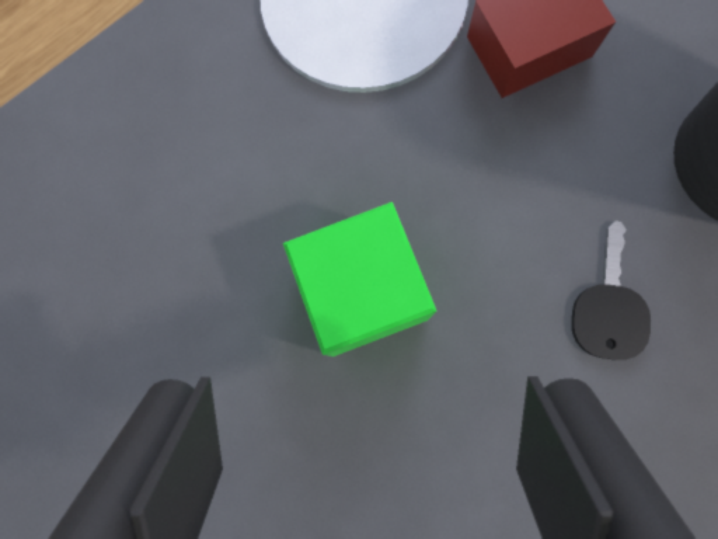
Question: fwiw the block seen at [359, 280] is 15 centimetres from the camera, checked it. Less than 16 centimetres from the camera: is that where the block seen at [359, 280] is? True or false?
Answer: true

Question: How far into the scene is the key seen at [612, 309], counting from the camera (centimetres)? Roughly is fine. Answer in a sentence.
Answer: The depth of the key seen at [612, 309] is 18 centimetres.

